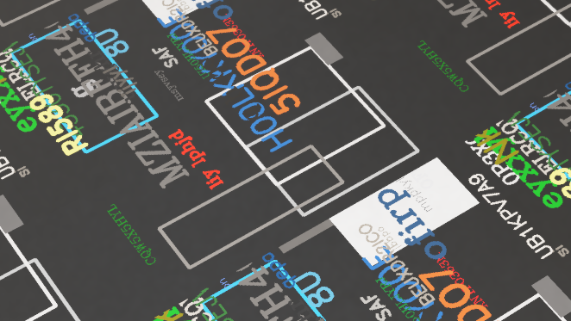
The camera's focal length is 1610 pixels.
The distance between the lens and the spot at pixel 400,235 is 22.5 centimeters.
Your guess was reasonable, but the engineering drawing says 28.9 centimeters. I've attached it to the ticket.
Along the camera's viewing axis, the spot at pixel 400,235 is 28.9 centimeters out.
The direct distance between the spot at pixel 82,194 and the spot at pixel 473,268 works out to 7.2 centimeters.
